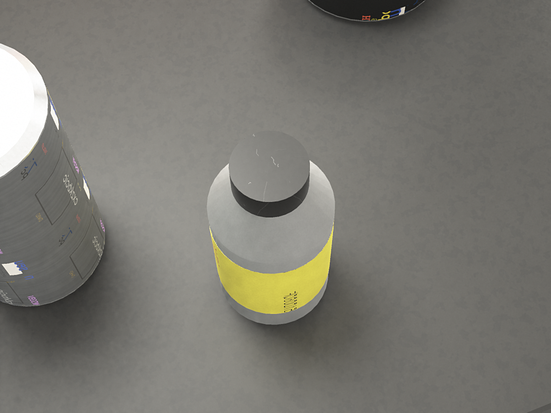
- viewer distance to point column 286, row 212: 33 centimetres
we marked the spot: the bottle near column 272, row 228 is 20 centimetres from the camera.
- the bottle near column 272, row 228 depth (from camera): 20 centimetres
